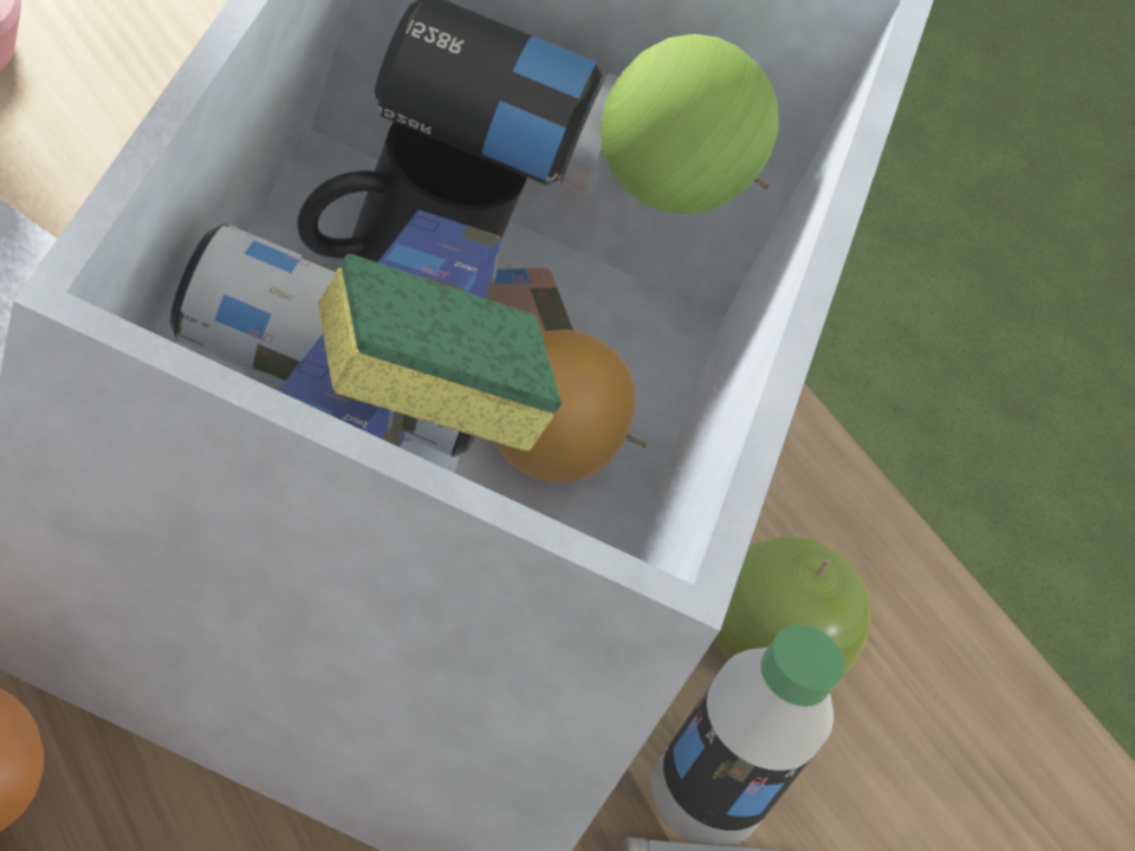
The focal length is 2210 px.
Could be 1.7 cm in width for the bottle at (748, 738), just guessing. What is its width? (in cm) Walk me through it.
Depth ~ 89.3 cm
Endpoints: (702, 696), (801, 770)
Size in pixels = sqrt((801 - 702)**2 + (770 - 696)**2) = 124 px
True size = depth * size in pixels / focal length = 89.3 * 124 / 2210 = 5.0 cm
